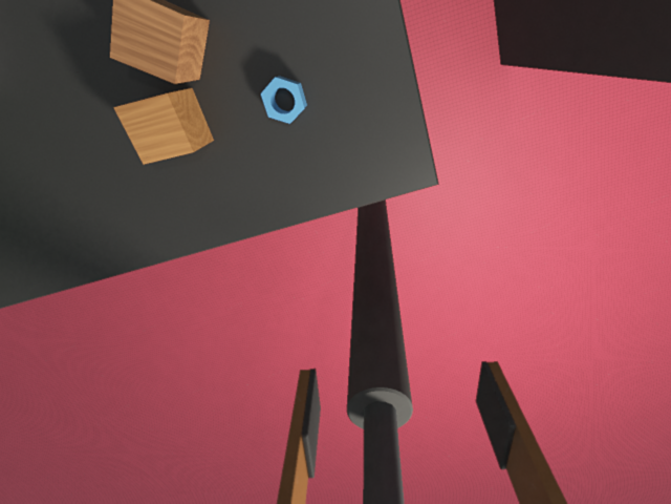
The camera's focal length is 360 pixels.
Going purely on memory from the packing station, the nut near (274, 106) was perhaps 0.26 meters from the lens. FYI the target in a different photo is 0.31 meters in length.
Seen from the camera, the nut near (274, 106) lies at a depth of 0.317 meters.
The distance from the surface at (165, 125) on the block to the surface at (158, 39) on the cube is 0.06 meters.
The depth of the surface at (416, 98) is 0.313 meters.
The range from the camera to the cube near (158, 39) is 0.269 meters.
